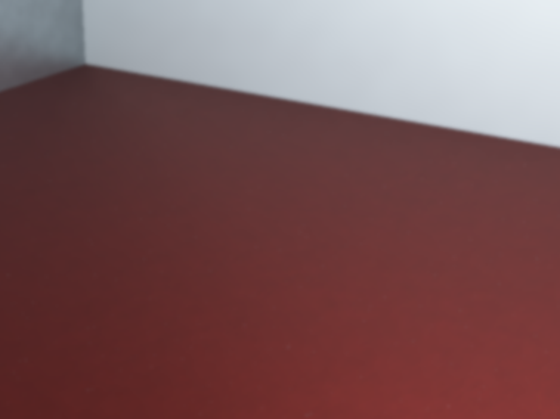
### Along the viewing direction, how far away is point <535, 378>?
222 cm

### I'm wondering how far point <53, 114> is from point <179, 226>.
105 cm

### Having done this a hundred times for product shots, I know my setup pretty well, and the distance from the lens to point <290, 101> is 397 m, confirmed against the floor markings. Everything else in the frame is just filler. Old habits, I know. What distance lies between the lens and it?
I think there's been a mix-up: it looks like 397 cm, not 397 m.

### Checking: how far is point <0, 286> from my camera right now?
256 cm

